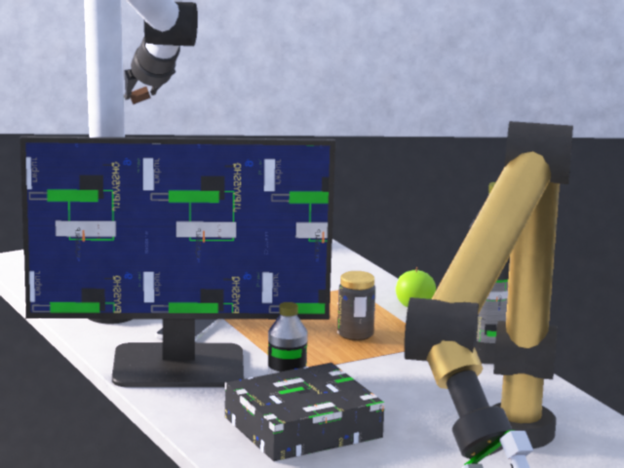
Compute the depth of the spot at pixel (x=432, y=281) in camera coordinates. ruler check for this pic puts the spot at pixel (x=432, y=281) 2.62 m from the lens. 2.62 m
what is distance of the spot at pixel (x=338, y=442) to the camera About 2.19 m
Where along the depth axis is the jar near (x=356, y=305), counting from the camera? About 2.49 m
